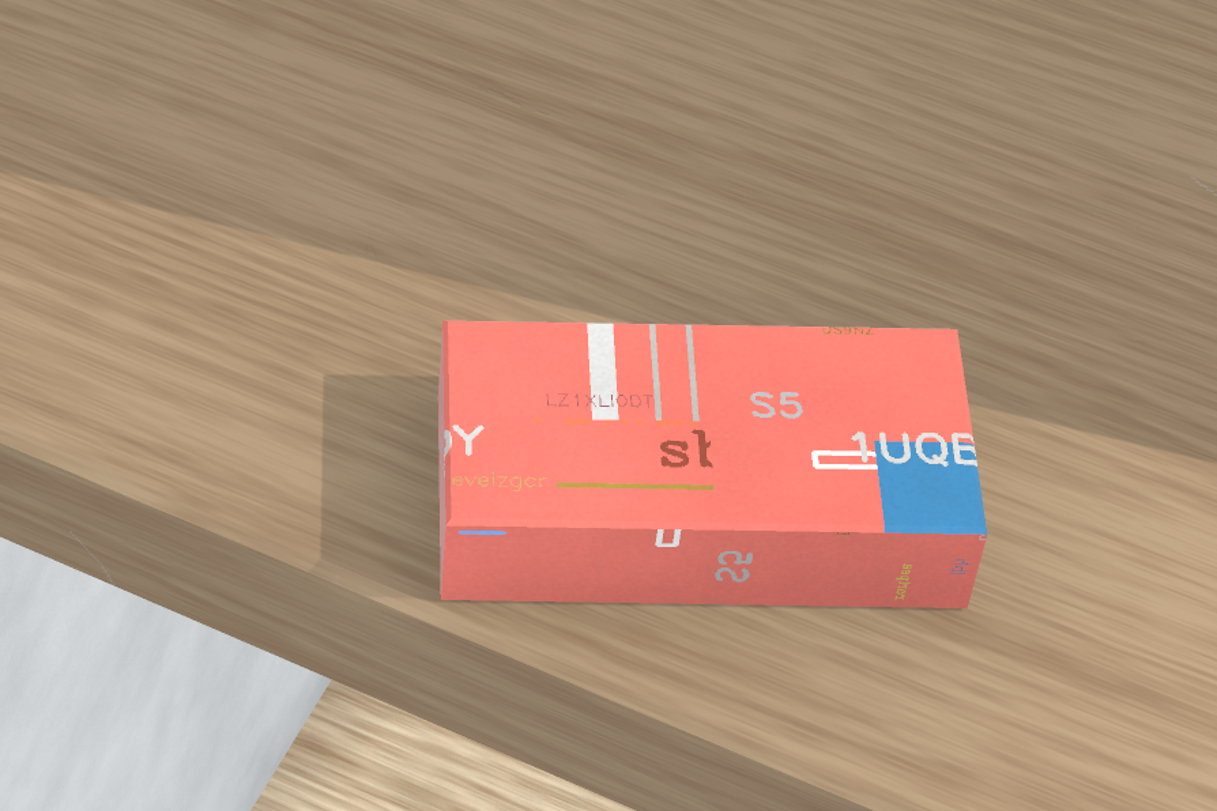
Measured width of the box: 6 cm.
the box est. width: 6 cm
